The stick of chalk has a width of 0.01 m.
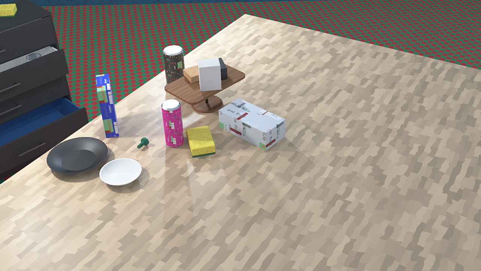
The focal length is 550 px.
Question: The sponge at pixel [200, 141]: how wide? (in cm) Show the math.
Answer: Depth ≈ 155.4 cm
Edge pixels: (188, 143), (212, 139)
Size in the image = √((212 - 188)² + (143 - 139)²) = 24 px
Physical size = depth × size in the image / focal length = 155.4 × 24 / 550 = 6.8 cm
